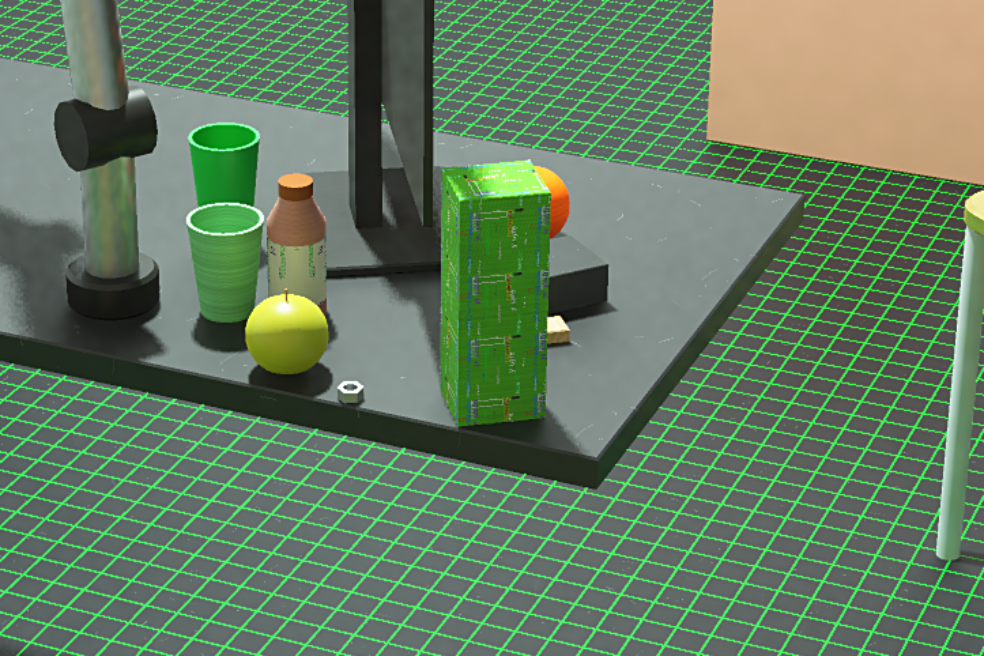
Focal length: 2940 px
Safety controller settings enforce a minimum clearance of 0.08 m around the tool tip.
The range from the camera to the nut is 2.5 m.
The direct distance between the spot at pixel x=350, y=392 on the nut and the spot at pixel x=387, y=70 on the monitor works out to 0.3 m.
